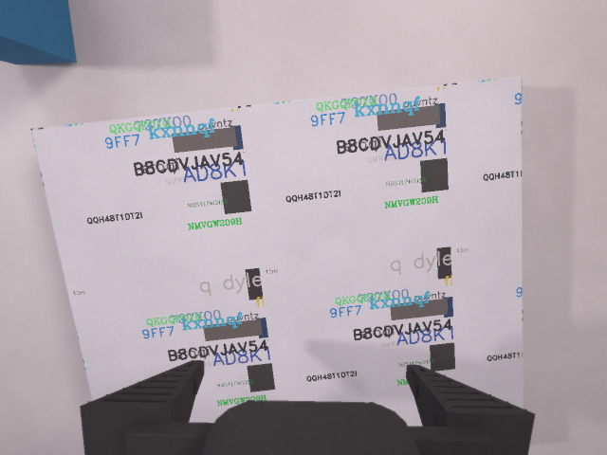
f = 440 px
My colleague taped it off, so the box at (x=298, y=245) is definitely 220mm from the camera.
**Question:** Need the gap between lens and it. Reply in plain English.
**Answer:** It's 220mm, as stated.

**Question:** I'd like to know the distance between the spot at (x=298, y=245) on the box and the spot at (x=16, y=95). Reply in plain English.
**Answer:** 172mm

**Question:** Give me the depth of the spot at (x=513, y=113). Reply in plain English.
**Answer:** The camera is 210mm from the spot at (x=513, y=113).

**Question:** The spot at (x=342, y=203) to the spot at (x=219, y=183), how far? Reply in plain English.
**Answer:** I get 60mm.

